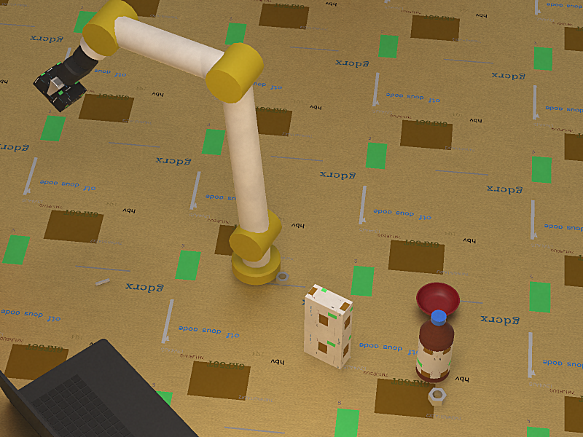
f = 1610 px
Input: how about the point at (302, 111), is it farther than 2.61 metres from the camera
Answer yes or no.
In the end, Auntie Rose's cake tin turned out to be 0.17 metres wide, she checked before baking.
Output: yes
